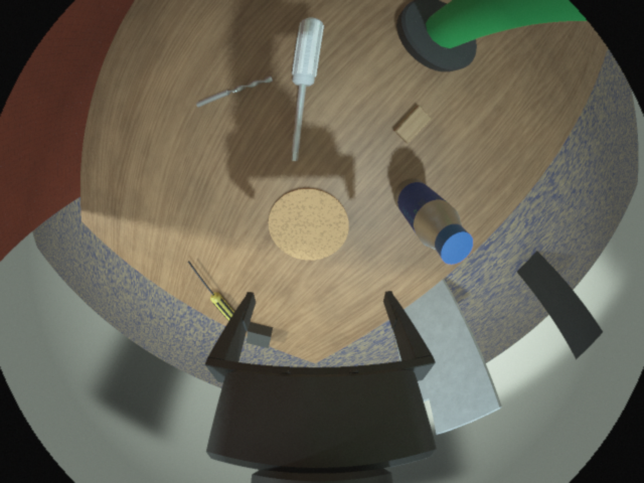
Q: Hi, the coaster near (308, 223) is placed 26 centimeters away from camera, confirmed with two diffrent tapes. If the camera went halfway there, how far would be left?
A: 13 centimeters
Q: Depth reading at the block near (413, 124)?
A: 18.7 centimeters
